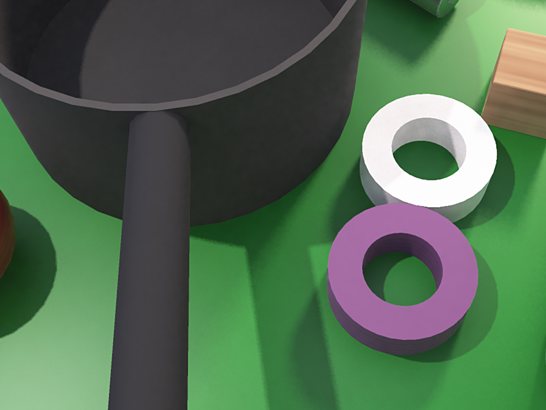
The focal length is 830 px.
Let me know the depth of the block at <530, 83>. 0.36 metres
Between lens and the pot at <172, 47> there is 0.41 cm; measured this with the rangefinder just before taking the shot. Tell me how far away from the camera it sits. 0.41 cm can't be right. It looks like about 0.41 metres.
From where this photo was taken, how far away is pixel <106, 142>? 0.3 metres
